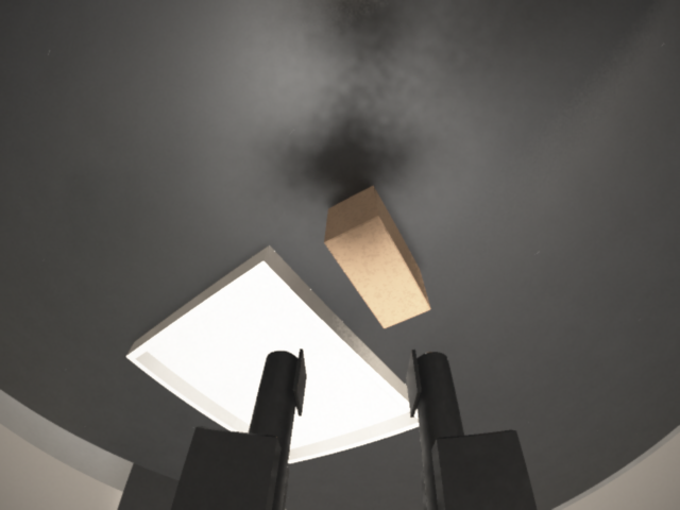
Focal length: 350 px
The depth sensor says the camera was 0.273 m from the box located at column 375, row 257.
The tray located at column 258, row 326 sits 0.4 m from the camera.
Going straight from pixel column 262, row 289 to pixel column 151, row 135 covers 0.198 m.
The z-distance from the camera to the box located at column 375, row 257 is 0.273 m.
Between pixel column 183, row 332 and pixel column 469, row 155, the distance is 0.39 m.
